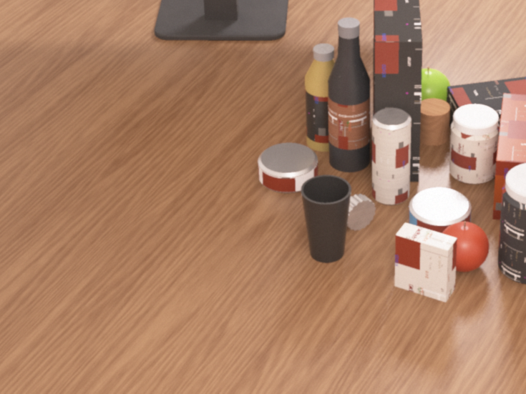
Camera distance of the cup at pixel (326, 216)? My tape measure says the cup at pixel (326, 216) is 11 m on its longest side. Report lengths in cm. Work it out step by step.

11 m can't be right, so I'll go by the picture.
Actual size ~ 11.5 cm
Edges: (325, 175), (325, 262)
Size in pixels = 262 - 175 = 87 px
Focal length ~ 1410 px
Depth = focal length * actual size / size in pixels = 1410 * 11.5 / 87 = 186.4 cm
